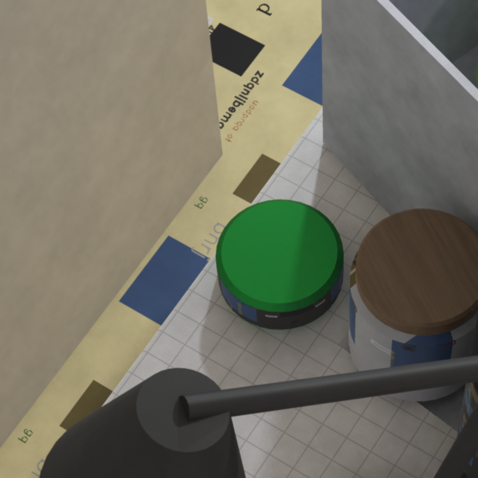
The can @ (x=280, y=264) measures 84 mm across.
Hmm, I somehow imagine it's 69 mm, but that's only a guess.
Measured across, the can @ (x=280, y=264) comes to 84 mm.
